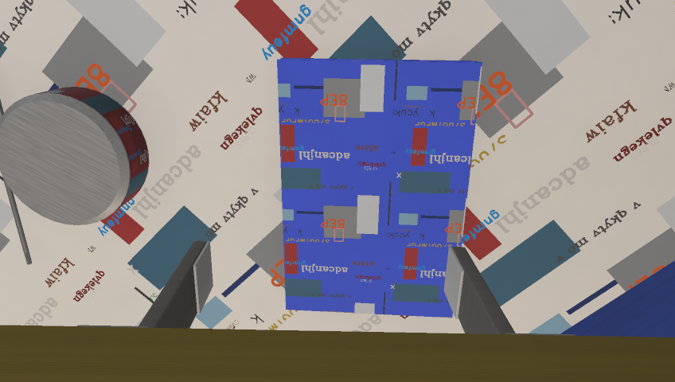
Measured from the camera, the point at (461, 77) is 27cm away.
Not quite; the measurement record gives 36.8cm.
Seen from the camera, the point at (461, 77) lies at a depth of 36.8cm.
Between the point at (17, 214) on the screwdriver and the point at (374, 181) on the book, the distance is 34.3cm.
